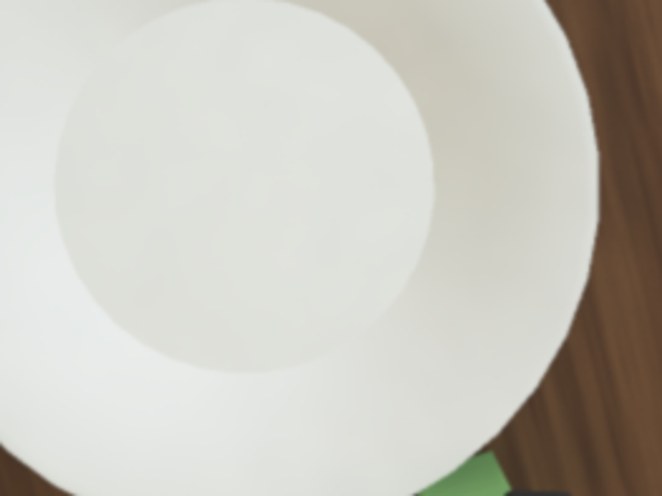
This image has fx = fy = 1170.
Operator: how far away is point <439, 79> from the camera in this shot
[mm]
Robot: 276 mm
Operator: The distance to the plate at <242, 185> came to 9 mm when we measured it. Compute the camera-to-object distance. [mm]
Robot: About 282 mm, going by the photo. Is 9 mm a typo?
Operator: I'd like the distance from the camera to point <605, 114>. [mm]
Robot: 288 mm
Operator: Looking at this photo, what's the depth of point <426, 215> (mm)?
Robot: 286 mm
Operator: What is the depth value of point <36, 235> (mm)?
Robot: 279 mm
